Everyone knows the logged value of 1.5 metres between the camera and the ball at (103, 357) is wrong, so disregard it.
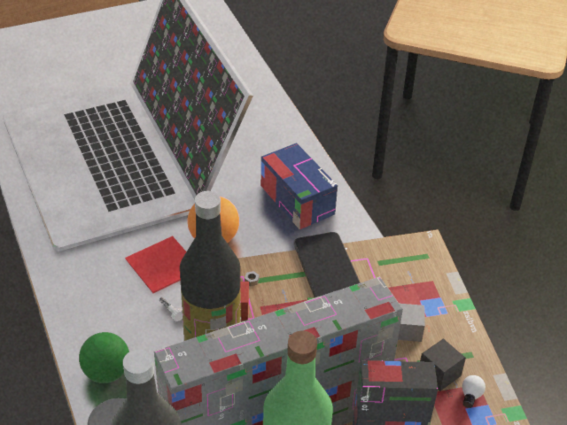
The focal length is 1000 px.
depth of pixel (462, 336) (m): 1.42
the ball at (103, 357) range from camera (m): 1.3
